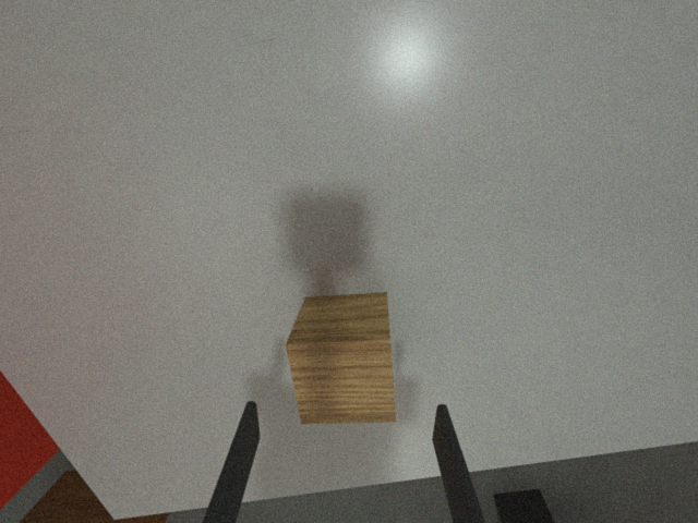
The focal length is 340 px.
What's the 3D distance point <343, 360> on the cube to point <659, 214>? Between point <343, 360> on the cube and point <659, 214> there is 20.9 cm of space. I get 20.9 cm.
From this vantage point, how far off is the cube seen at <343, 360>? It's 19.3 cm away.
